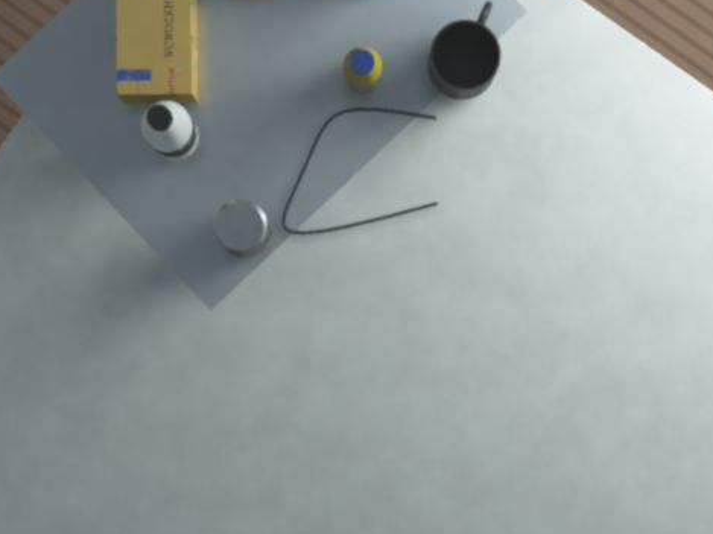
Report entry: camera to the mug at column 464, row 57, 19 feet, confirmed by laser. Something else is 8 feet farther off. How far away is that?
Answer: 27 feet
